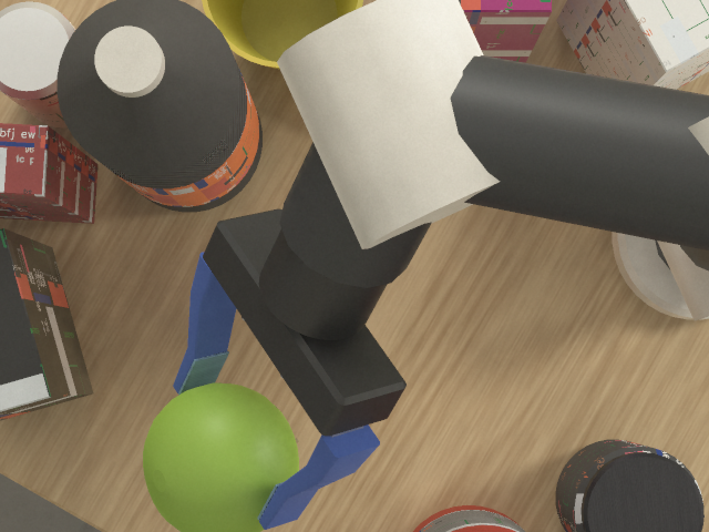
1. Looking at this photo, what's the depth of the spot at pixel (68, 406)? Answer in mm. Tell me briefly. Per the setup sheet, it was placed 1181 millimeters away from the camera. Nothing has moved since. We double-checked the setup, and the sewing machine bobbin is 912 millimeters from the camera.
1181 millimeters.
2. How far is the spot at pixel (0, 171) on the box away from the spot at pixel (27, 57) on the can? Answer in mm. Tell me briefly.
Straight line: 86 millimeters.
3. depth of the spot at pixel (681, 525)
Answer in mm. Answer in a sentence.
That's 1041 millimeters.
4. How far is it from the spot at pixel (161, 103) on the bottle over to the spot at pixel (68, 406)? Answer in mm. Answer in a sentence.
I get 319 millimeters.
